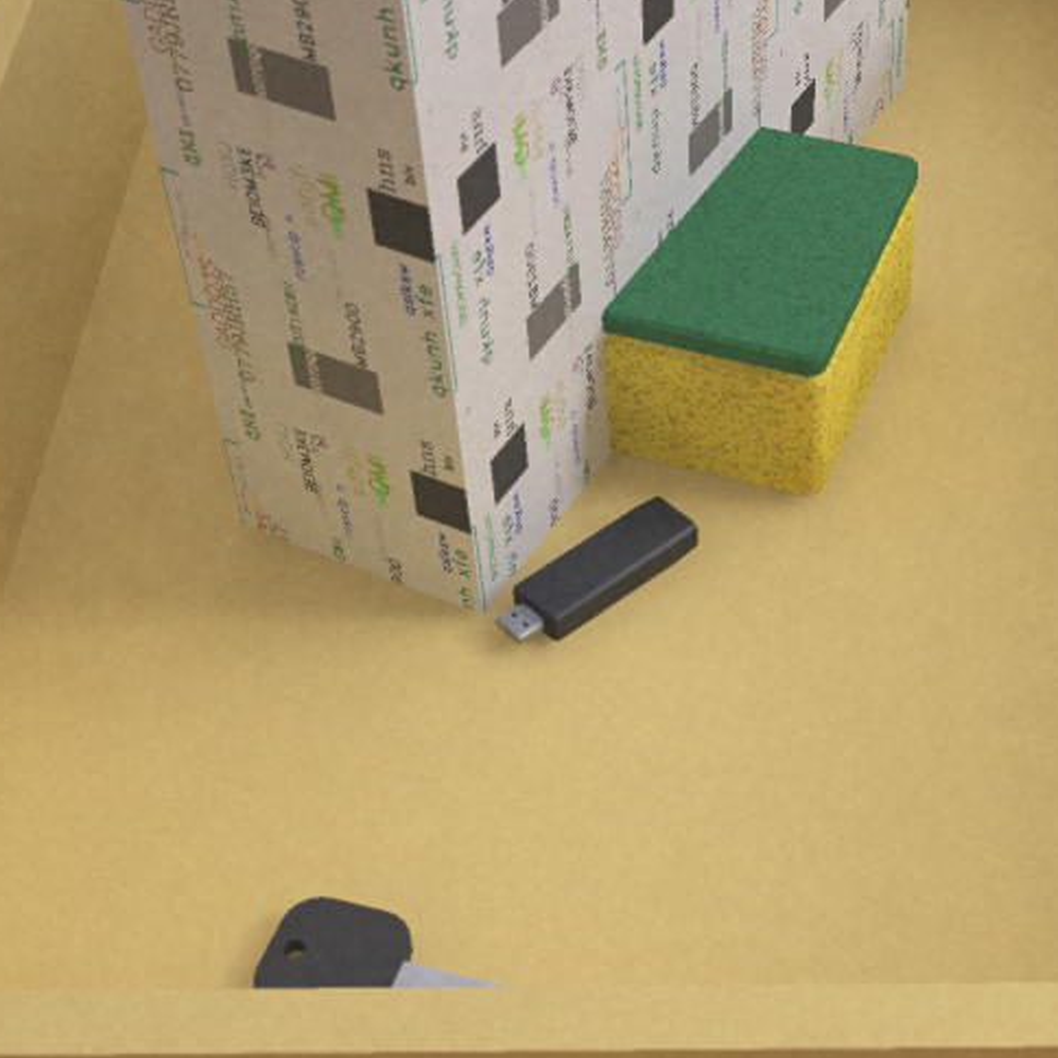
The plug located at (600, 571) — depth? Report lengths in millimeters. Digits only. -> 462
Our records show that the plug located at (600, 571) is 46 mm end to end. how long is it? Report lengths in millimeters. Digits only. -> 46
